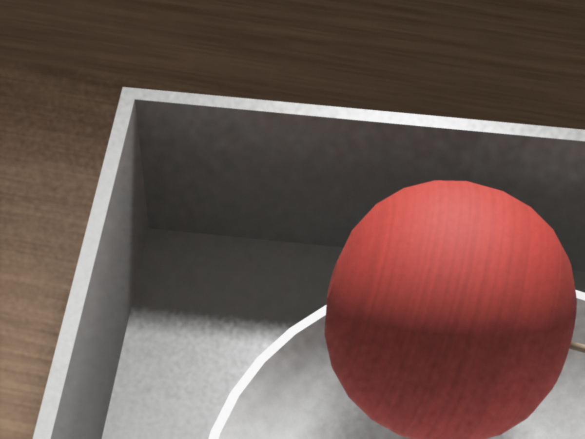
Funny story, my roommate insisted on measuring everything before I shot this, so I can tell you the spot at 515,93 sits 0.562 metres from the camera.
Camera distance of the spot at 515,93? 0.562 metres
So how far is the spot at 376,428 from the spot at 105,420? 0.082 metres
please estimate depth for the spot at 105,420 0.475 metres
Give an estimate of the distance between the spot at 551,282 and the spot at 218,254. 0.145 metres
